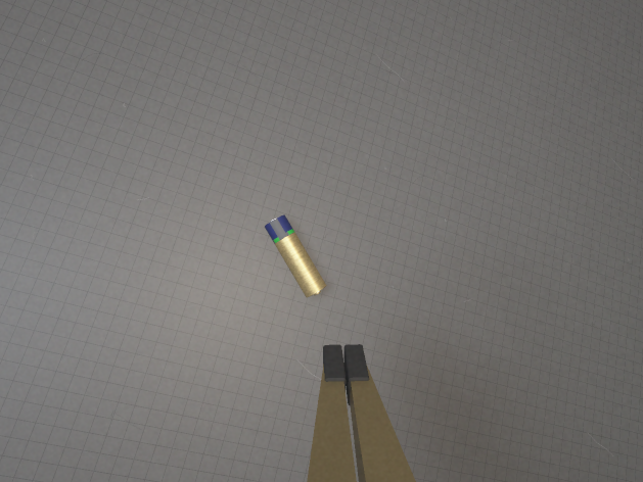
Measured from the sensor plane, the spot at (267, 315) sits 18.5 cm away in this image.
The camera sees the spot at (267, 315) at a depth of 18.5 cm.
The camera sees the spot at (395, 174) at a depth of 21.5 cm.
